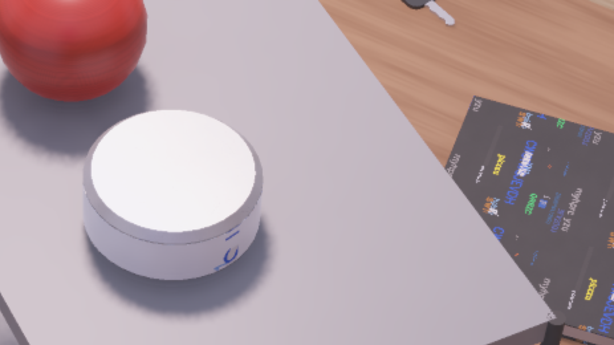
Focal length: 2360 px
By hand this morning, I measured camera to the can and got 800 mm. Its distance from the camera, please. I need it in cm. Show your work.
Distance from the camera ~ 80.0 cm, as given
Answer: 80.0 cm
